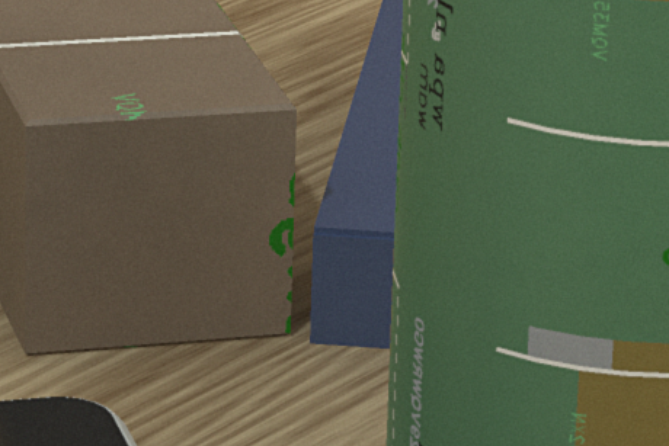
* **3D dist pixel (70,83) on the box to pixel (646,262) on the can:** 0.171m
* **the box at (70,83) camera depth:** 0.659m
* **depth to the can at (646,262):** 0.511m
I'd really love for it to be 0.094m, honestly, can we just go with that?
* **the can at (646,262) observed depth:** 0.511m
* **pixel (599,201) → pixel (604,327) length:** 0.017m
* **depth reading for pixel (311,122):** 0.761m
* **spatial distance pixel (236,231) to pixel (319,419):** 0.037m
